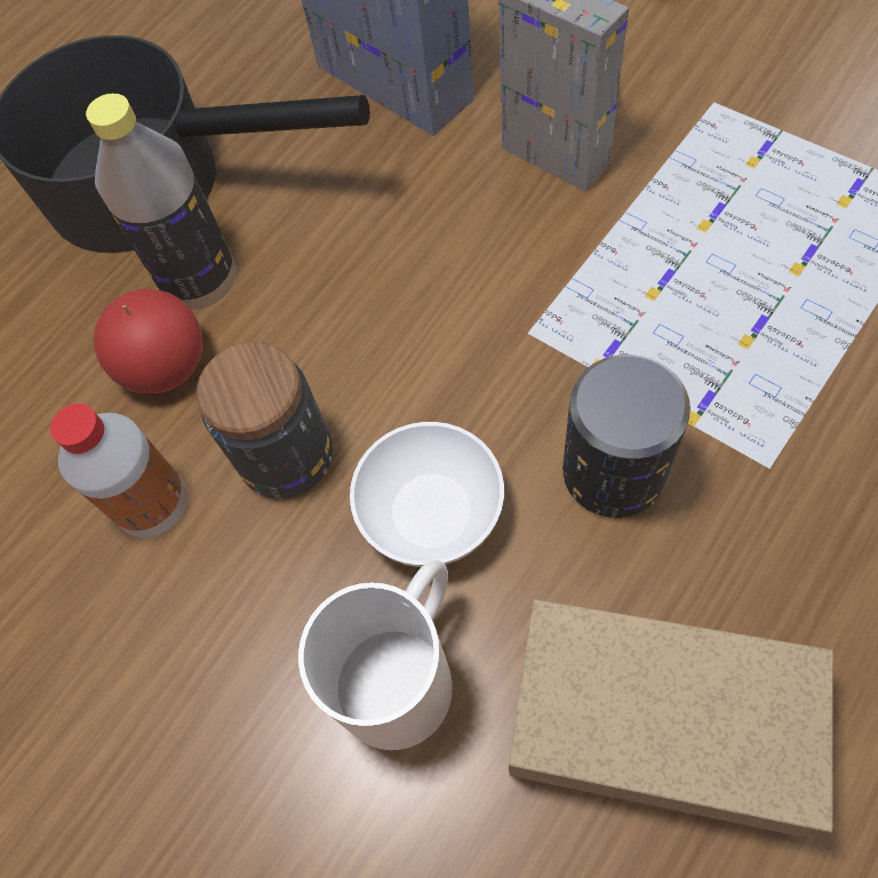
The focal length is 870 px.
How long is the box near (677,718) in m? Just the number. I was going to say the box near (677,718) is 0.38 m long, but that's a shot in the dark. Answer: 0.175
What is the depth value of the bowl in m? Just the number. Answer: 0.647
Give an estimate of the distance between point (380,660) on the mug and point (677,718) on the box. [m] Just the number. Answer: 0.198
